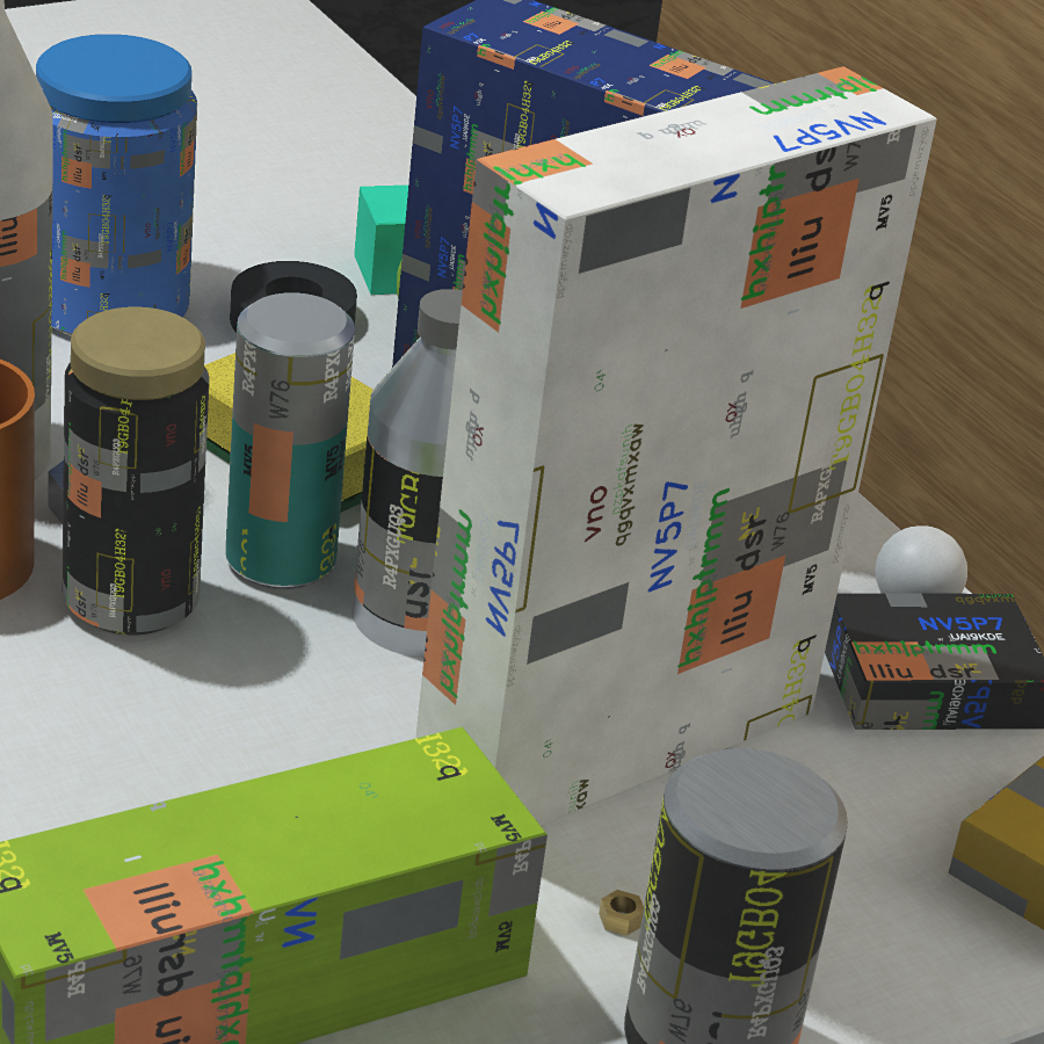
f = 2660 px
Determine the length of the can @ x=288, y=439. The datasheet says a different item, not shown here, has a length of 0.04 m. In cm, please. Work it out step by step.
Depth ≈ 122.3 cm
Edge pixels: (280, 588), (298, 293)
Size in the image = √((298 − 280)² + (588 − 293)²) = 296 px
Physical size = depth × size in the image ÷ focal length = 122.3 × 296 ÷ 2660 = 13.6 cm
